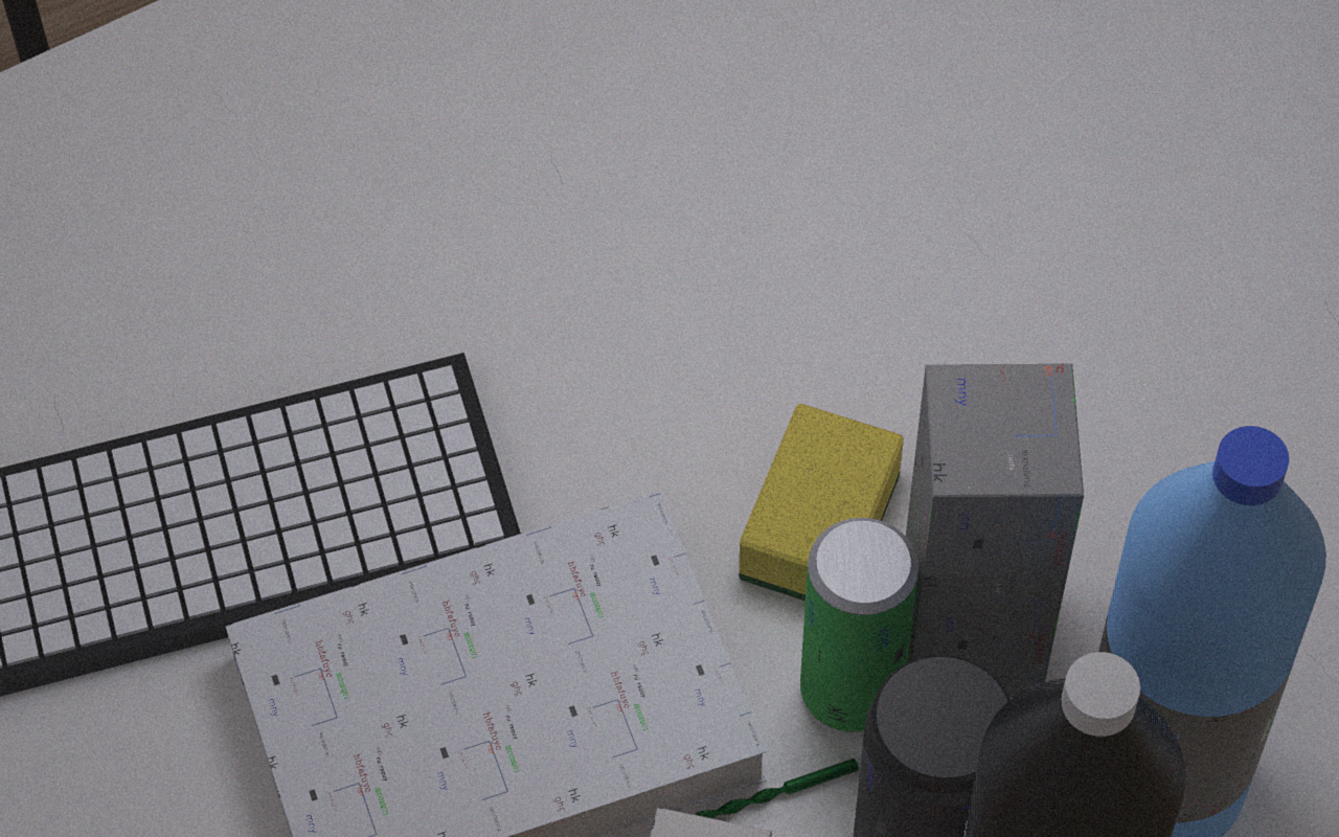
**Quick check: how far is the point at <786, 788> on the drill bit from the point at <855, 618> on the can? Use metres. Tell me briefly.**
Around 0.13 m.

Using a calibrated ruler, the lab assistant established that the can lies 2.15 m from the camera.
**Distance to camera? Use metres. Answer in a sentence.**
It's 2.15 m, as stated.

